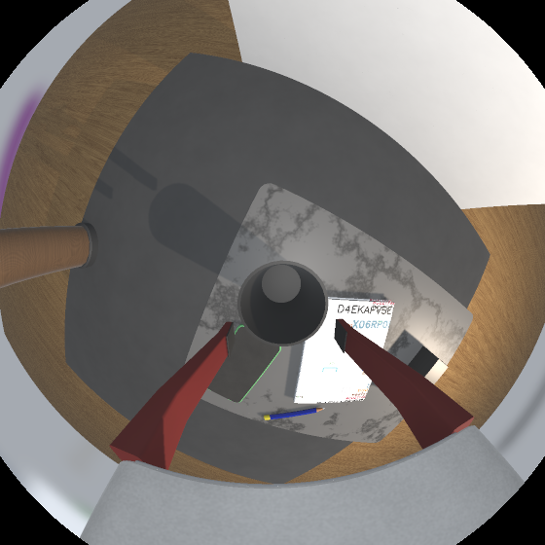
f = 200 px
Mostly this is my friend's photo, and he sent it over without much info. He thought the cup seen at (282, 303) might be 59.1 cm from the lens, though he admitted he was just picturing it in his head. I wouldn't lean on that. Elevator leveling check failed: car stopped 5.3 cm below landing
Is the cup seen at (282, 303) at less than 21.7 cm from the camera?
No.
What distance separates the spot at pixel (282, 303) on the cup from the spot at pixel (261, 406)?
21.6 cm.
